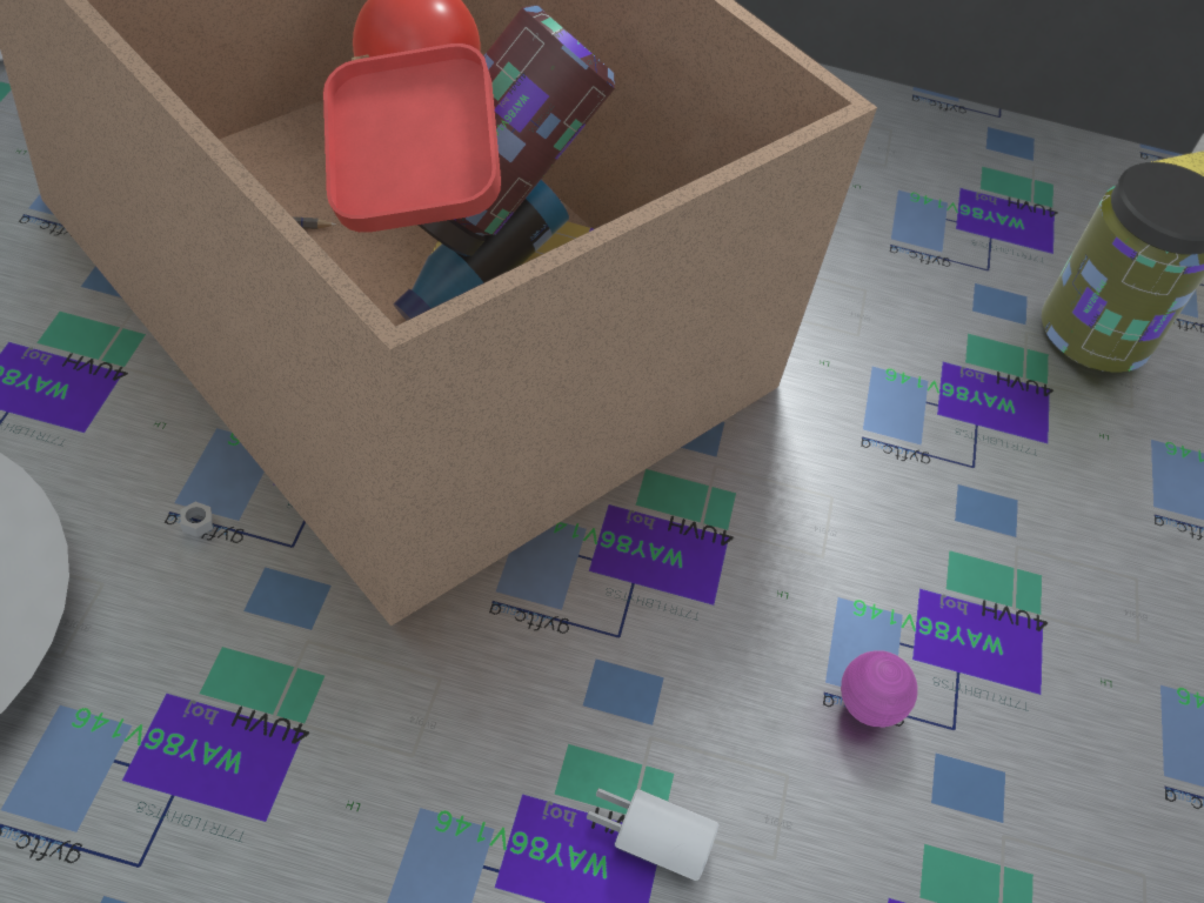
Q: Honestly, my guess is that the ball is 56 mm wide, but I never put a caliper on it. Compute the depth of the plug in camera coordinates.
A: 621 mm
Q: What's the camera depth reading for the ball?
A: 672 mm
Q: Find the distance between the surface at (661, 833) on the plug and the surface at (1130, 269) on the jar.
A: 465 mm
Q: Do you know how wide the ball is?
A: 39 mm
